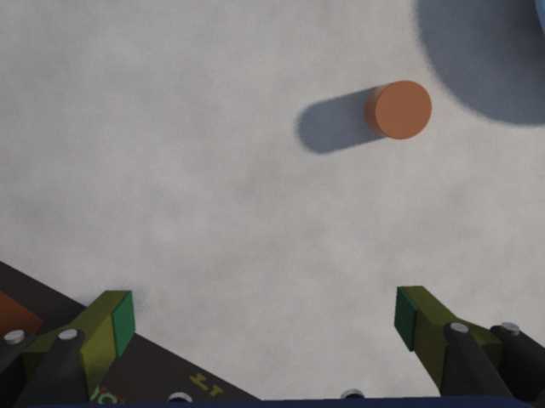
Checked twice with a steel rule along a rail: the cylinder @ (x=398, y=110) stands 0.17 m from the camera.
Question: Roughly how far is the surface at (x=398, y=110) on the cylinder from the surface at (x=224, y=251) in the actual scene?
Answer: Straight line: 0.116 m.

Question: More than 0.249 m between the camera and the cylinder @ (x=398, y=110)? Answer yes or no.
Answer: no

